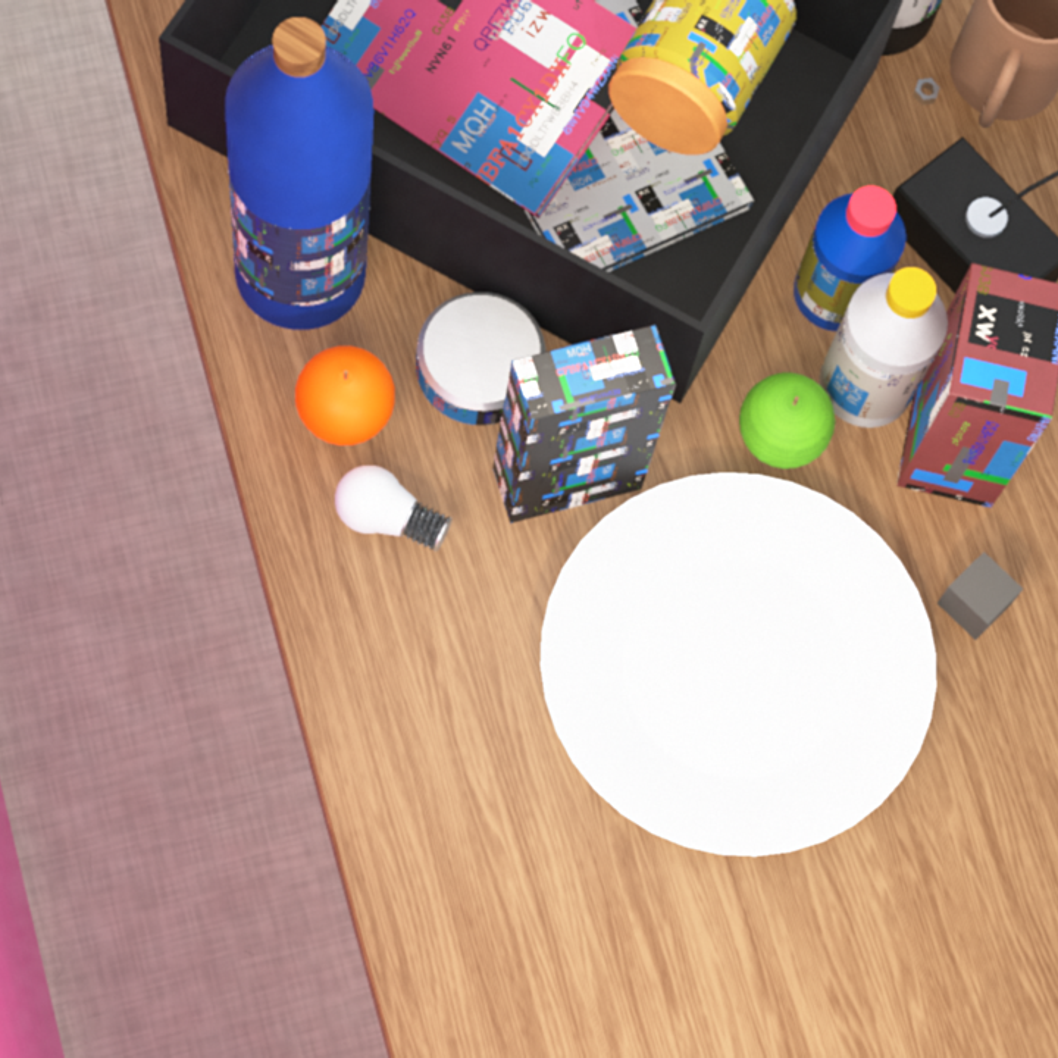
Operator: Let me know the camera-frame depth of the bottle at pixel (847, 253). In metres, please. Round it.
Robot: 1.8
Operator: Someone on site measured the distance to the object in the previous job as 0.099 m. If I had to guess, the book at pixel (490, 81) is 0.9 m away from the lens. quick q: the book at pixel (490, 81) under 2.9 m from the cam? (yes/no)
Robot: Yes
